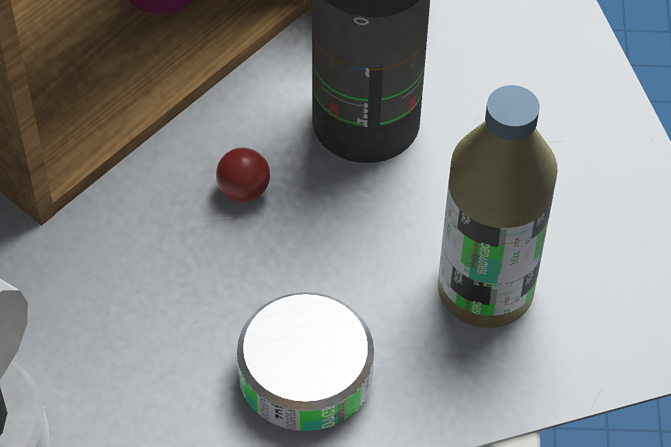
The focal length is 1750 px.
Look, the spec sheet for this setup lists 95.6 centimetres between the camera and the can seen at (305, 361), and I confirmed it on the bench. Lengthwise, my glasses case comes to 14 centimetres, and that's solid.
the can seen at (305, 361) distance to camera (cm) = 95.6
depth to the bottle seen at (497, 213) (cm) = 91.4
